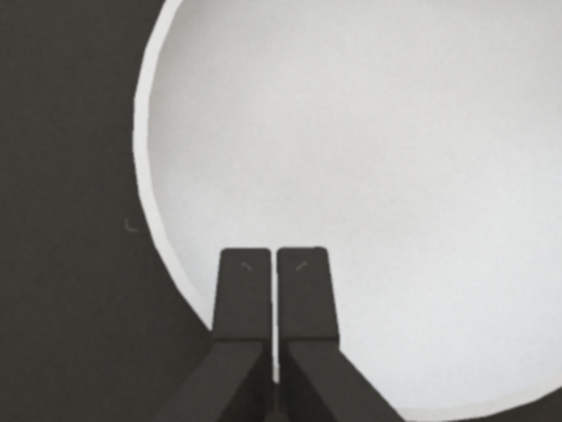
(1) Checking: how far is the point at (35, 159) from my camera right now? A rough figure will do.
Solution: 16 cm or so.
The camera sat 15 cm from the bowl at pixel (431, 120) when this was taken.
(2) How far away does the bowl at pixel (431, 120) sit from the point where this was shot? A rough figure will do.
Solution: Depth: 15 cm.
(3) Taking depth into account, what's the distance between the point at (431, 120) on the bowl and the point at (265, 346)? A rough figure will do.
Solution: It comes to 9 cm.
